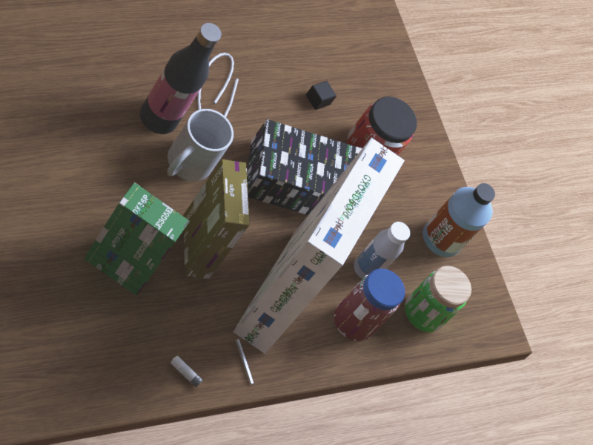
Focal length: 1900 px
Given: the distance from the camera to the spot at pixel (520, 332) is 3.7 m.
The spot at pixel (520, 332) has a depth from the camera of 3.7 m.
